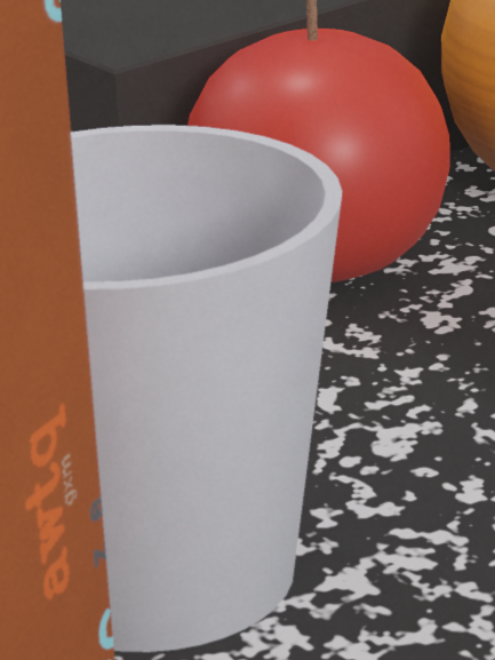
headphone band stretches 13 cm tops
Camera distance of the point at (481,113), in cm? The point at (481,113) sits about 58.8 cm away.
